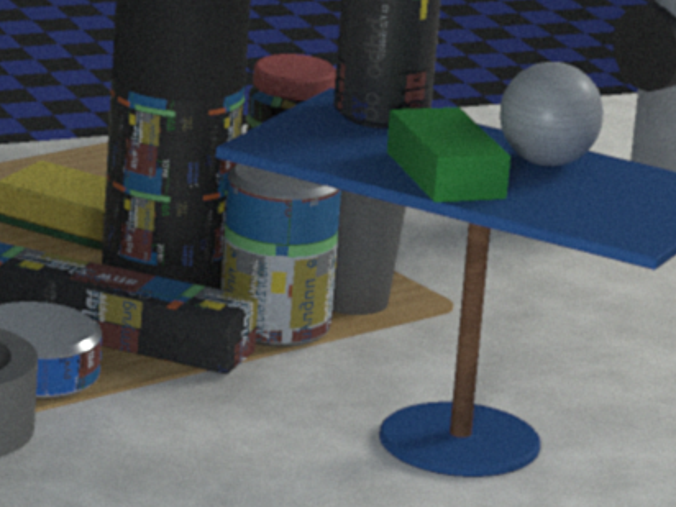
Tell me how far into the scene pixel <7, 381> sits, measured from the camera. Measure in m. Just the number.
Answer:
2.3
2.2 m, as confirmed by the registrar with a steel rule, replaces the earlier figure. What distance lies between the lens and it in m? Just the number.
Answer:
2.2
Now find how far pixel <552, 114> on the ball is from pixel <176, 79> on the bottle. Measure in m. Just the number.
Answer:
0.3
